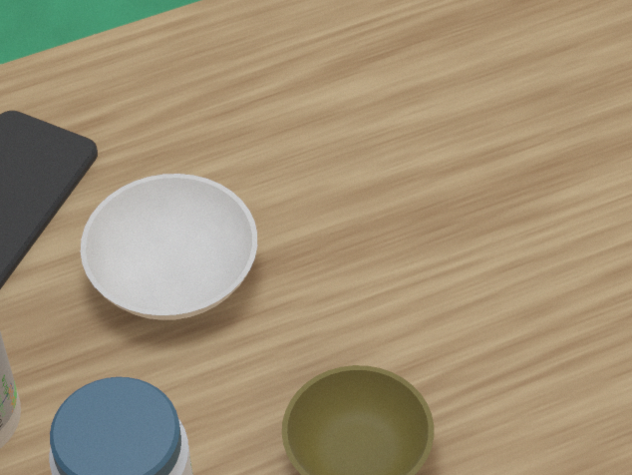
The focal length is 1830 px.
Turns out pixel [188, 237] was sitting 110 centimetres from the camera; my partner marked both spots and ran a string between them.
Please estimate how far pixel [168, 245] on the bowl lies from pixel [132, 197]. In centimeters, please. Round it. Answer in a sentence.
It comes to 4 centimetres.
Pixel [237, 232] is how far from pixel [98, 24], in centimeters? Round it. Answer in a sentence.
I get 107 centimetres.
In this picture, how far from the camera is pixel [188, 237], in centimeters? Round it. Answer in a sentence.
You said it's 110 centimetres.
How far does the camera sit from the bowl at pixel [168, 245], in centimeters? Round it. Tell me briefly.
Depth: 110 centimetres.
